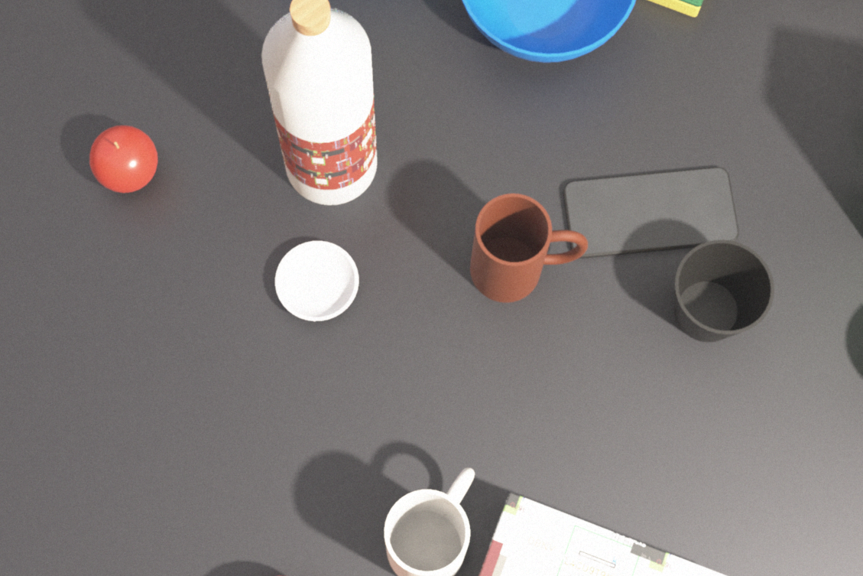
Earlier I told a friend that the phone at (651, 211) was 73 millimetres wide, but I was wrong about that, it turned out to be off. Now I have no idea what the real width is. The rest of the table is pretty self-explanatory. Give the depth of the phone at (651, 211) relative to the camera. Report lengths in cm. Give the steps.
True span ≈ 7.5 cm
Endpoints: (647, 174), (654, 251)
Span in the image = √((654 − 647)² + (251 − 174)²) = 77 px
Focal length ≈ 1440 px
Distance from the camera = focal length × true span ÷ span in the image = 1440 × 7.5 ÷ 77 = 140.3 cm
